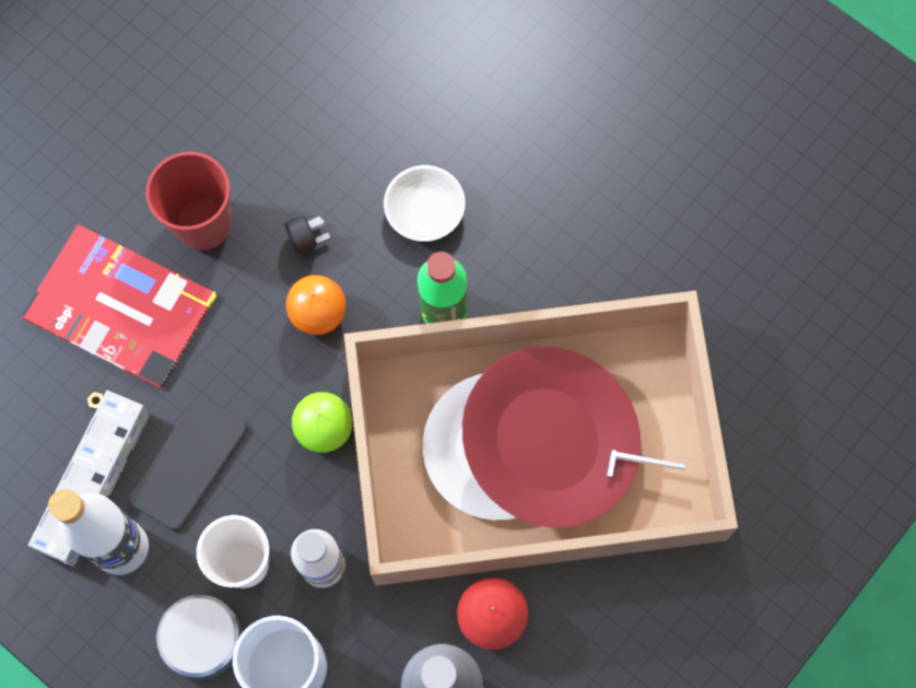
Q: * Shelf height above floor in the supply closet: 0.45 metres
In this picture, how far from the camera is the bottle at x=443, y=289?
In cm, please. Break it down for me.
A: Real span ≈ 5.1 cm
Edges: (418, 289), (466, 284)
Apparent span = √((466 − 418)² + (289 − 284)²) = 48 px
Focal length ≈ 1550 px
Depth = focal length × real span / apparent span = 1550 × 5.1 / 48 = 164.7 cm
